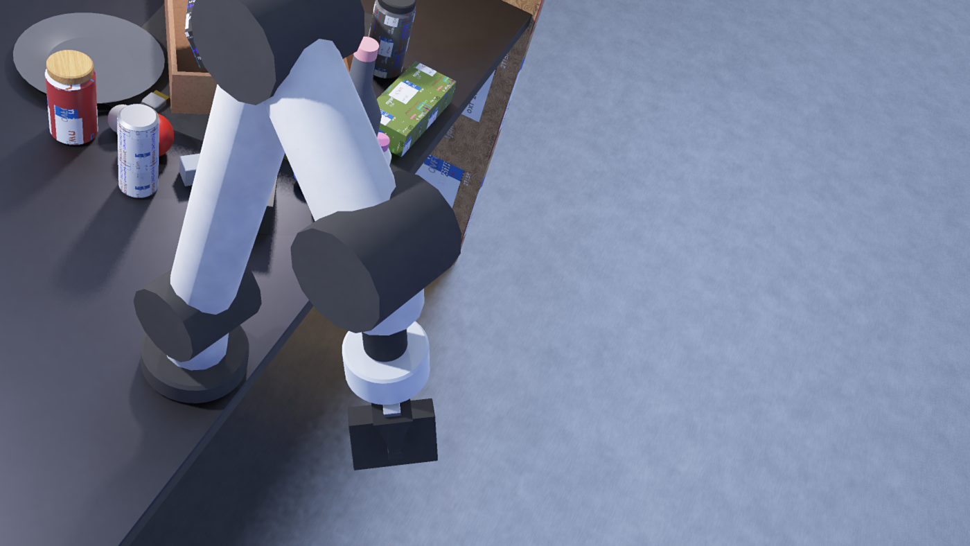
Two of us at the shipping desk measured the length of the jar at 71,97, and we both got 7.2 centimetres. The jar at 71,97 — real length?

7.2 centimetres

